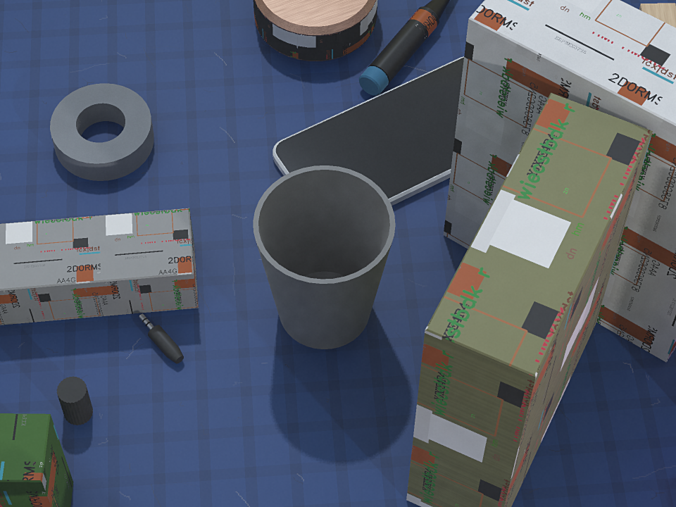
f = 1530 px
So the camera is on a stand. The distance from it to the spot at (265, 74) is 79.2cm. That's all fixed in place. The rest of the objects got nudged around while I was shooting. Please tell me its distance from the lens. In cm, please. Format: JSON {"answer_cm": 79.2}
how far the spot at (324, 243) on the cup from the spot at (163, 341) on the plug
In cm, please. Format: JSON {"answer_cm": 8.6}
